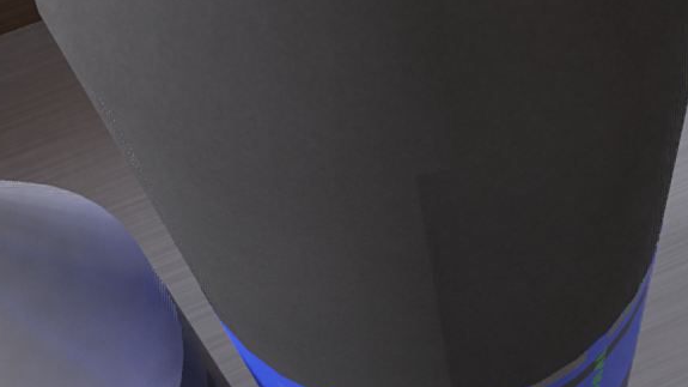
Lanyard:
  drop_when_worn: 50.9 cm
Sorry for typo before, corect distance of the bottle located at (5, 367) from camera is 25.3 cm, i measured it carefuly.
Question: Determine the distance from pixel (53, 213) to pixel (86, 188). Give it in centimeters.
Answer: 23.1 cm.

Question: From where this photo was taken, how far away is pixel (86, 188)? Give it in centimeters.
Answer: 50.3 cm.

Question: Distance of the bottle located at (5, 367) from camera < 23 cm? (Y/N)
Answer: N.

